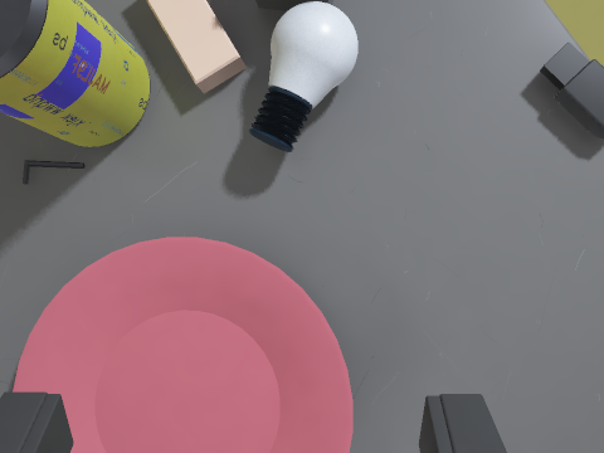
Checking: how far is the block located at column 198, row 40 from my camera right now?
34cm.
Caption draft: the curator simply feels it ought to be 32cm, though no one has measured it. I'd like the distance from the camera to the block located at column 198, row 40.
34cm.
